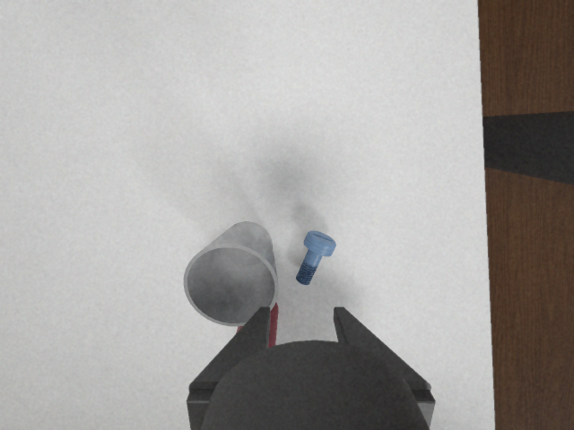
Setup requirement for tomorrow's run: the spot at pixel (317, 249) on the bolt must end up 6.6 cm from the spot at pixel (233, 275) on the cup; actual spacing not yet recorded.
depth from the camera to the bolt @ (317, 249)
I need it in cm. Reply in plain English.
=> The depth is 24.6 cm.
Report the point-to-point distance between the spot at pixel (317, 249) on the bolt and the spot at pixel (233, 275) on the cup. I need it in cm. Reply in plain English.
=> My estimate is 8.7 cm.
